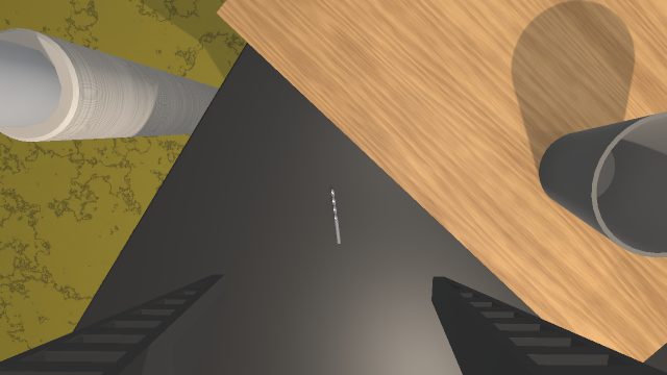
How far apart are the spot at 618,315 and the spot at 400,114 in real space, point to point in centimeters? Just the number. 26.9
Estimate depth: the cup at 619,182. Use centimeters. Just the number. 31.5
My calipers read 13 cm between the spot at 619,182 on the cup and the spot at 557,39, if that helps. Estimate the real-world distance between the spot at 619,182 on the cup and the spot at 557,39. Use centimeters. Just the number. 13
